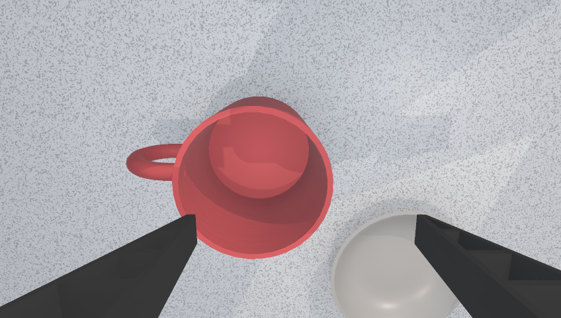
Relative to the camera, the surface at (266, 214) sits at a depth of 0.223 m.
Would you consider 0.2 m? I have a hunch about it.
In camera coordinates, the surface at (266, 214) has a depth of 0.223 m.
